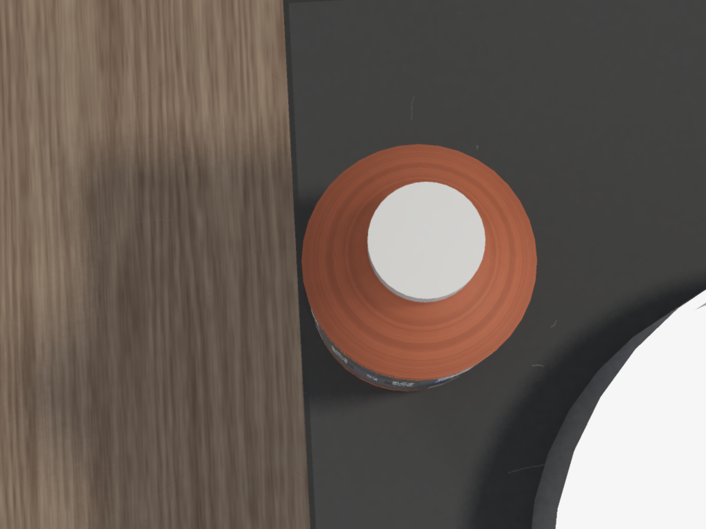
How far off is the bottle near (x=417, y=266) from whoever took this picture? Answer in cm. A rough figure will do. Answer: 54 cm
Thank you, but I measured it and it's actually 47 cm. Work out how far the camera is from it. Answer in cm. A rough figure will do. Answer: 47 cm
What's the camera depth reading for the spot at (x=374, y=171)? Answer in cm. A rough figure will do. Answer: 51 cm
